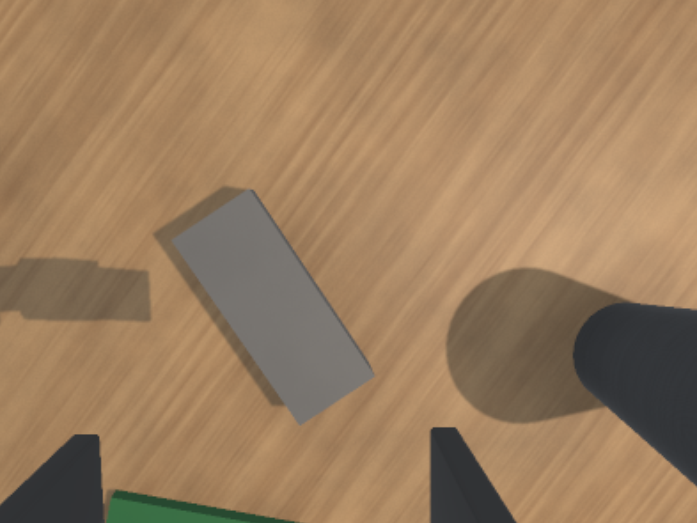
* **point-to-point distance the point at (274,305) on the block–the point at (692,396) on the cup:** 16 cm.
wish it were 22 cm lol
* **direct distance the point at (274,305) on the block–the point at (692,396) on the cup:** 16 cm.
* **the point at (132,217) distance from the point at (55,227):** 3.7 cm.
